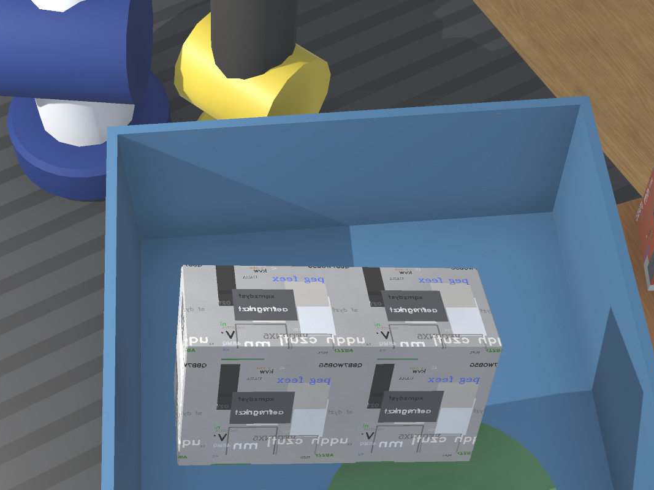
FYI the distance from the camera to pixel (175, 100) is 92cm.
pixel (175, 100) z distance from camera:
92cm
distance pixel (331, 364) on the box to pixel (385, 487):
12cm
